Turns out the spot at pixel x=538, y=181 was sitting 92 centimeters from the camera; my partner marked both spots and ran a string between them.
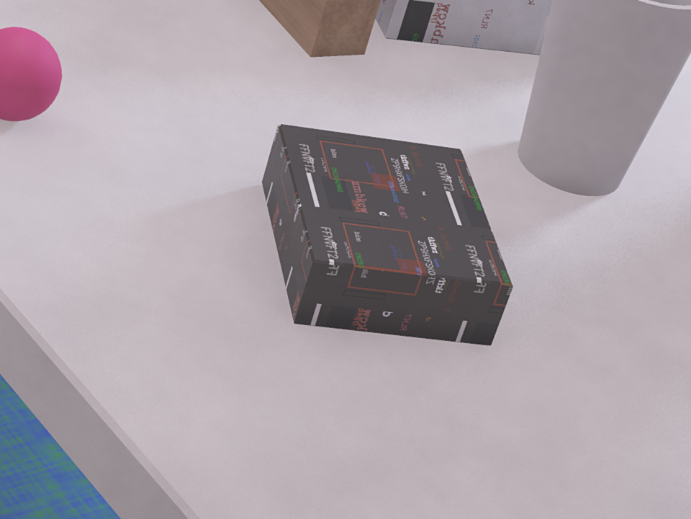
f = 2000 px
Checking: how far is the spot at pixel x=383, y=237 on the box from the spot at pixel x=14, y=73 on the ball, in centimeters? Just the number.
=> 16.8
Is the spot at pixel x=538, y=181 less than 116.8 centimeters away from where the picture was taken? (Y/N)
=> Y
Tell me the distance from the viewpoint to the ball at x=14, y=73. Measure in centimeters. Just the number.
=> 81.9
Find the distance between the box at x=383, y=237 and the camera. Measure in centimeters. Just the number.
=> 78.7
